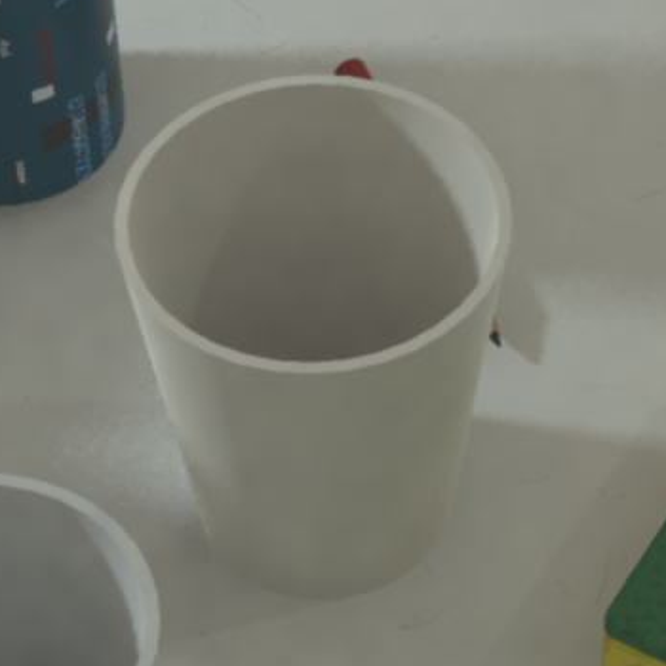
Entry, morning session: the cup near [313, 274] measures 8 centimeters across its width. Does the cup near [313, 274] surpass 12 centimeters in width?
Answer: No
